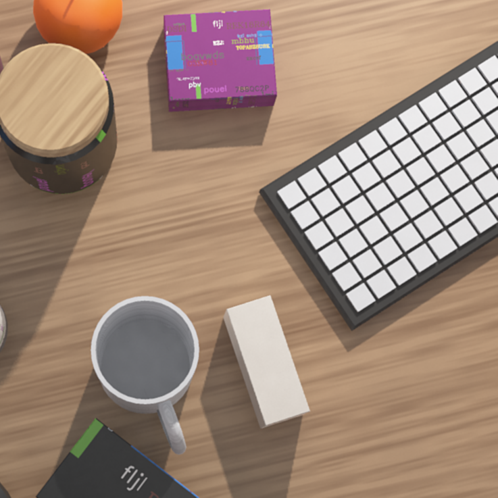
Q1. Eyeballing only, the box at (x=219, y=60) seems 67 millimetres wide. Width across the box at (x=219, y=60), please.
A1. 84 millimetres

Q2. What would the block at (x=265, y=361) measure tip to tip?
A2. 90 millimetres

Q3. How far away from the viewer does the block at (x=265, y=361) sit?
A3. 945 millimetres

